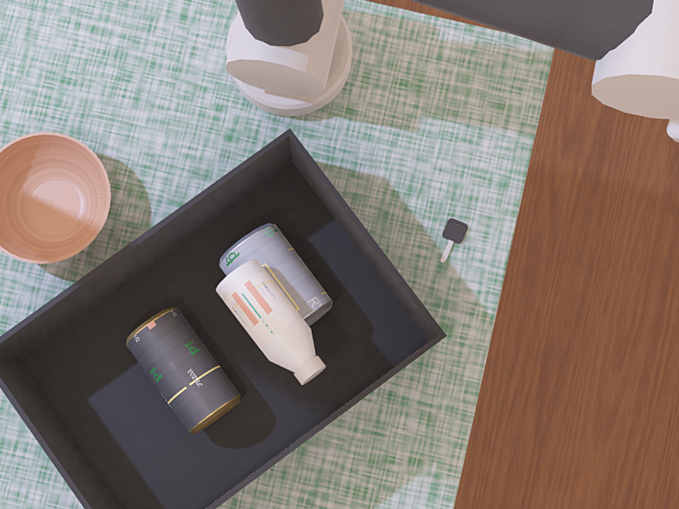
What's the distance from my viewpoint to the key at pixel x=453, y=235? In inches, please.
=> 46.9 in
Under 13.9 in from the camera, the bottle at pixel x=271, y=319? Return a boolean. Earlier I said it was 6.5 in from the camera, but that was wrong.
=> False
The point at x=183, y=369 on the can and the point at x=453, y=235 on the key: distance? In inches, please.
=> 12.9 in
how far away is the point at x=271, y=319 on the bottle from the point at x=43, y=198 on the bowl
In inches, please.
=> 12.6 in
